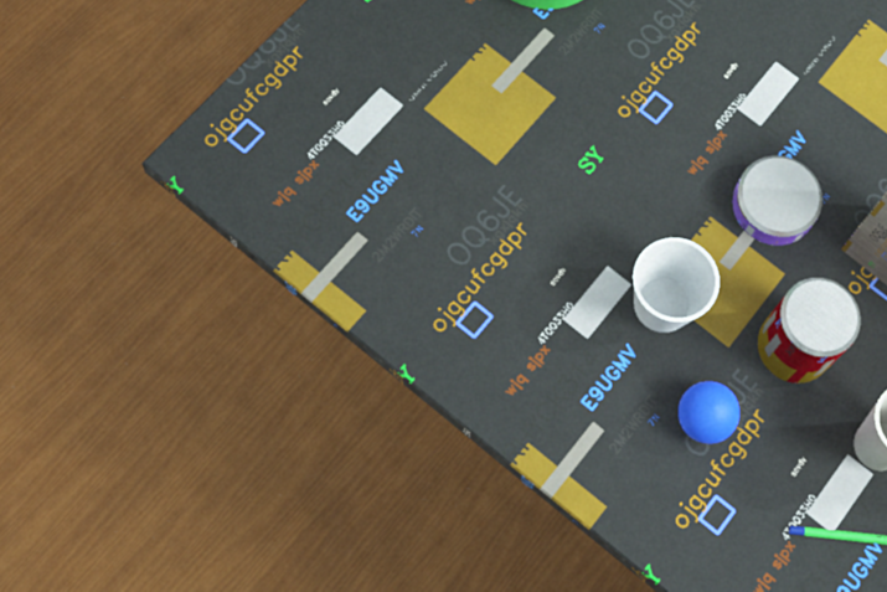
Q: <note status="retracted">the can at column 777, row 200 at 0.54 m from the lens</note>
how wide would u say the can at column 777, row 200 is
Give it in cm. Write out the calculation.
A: Distance from the camera ≈ 159.4 cm
Edge pixels: (742, 175), (811, 225)
Size in pixels = √((811 - 742)² + (225 - 175)²) = 85 px
Focal length ≈ 1620 px
True size = distance from the camera × size in pixels / focal length = 159.4 × 85 / 1620 = 8.4 cm
